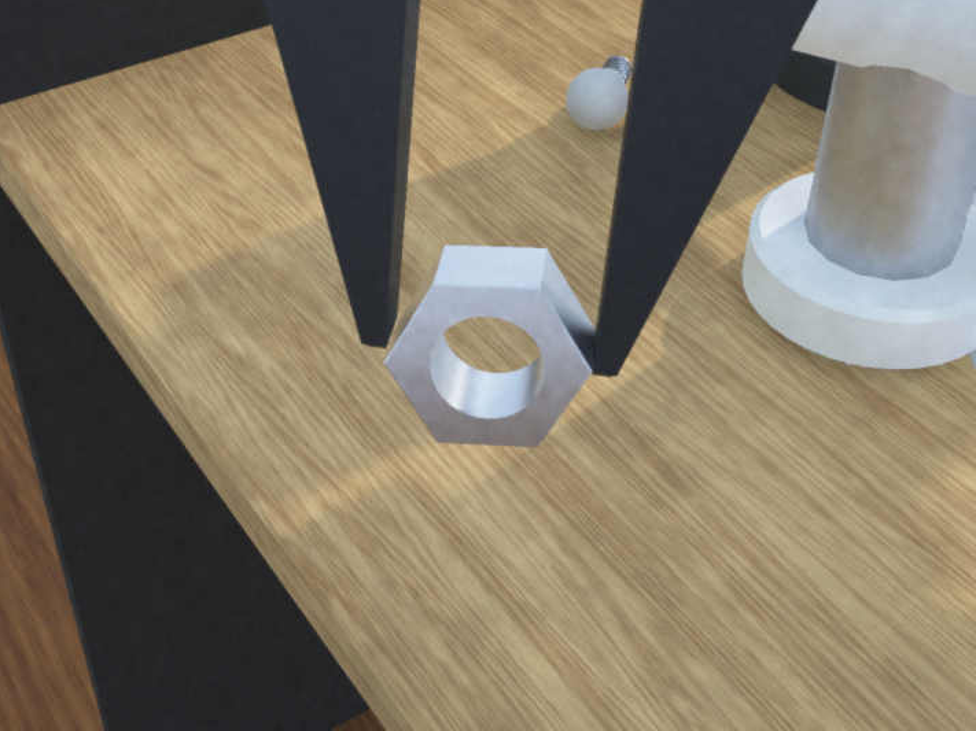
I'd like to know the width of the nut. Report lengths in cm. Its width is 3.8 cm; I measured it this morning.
3.8 cm
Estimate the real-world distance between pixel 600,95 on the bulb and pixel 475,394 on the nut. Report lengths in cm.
approximately 57.2 cm
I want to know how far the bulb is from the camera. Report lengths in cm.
approximately 82.6 cm
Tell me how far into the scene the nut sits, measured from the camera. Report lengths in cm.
approximately 28 cm
